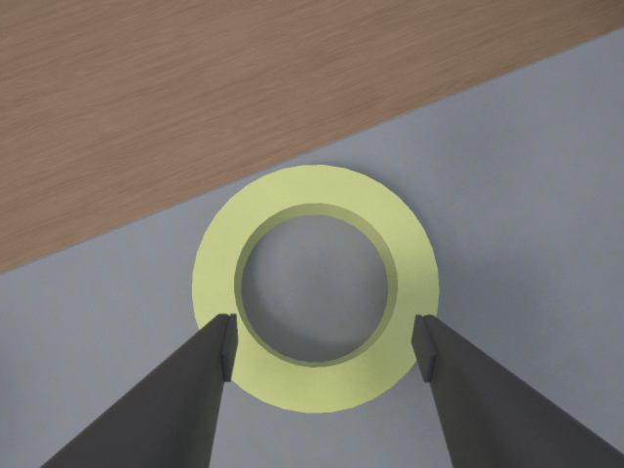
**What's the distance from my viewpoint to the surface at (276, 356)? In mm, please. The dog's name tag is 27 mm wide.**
199

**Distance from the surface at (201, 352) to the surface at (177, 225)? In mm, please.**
130

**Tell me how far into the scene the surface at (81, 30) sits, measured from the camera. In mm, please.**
1206

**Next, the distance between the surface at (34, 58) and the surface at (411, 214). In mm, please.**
1345

